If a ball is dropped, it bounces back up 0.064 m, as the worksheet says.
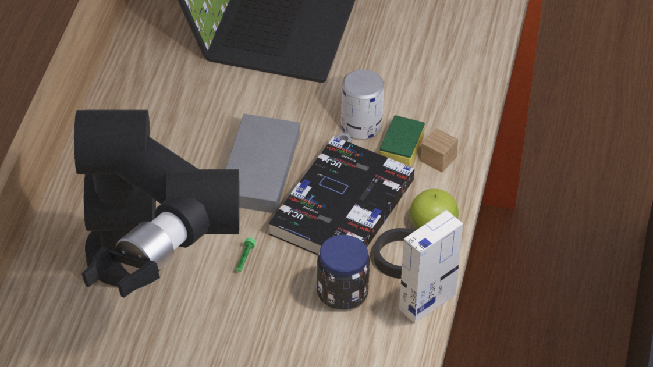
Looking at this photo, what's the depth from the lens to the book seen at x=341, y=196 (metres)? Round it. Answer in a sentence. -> The camera sees the book seen at x=341, y=196 at a depth of 3.3 m.
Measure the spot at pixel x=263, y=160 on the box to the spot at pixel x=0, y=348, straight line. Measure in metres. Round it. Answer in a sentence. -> Taking depth into account, the spot at pixel x=263, y=160 on the box and the spot at pixel x=0, y=348 are 0.6 m apart.
